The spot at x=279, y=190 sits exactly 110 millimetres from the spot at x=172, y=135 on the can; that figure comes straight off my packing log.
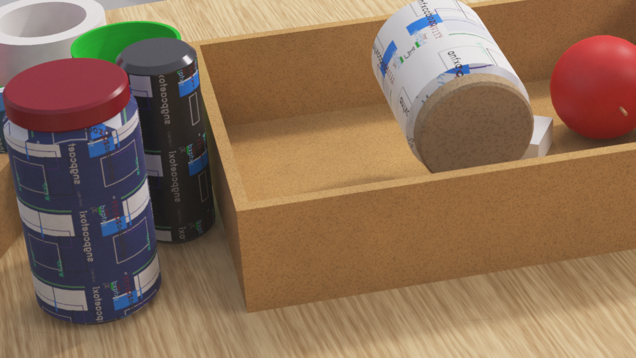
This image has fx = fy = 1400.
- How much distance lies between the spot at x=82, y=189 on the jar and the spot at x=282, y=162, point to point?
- 223 millimetres
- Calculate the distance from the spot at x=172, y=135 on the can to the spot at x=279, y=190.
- Using the given value, 110 millimetres.
